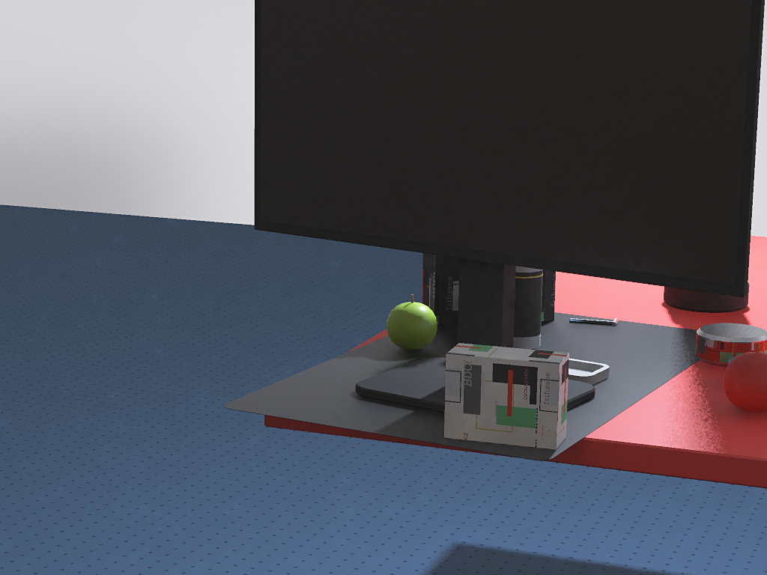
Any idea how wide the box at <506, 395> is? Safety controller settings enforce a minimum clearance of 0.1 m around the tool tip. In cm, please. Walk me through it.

Distance: about 167.2 cm
Edges: (445, 390), (566, 401)
Size in the image = sqrt((566 - 445)^2 + (401 - 390)^2) = 121 px
Focal length: about 1730 px
Physical size = distance * size in the image / focal length = 167.2 * 121 / 1730 = 11.7 cm
